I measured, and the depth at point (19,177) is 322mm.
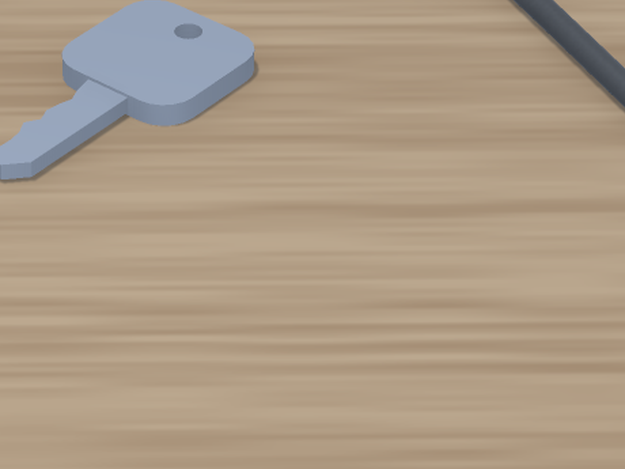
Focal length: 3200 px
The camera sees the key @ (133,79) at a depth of 333mm.
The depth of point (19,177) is 322mm.
